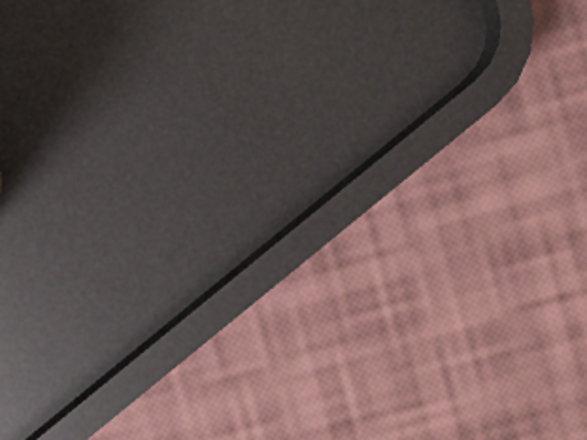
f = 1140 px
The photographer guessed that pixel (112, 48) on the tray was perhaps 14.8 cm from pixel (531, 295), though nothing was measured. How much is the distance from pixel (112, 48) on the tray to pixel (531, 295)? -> 10.2 cm
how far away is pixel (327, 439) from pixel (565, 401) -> 5.1 cm
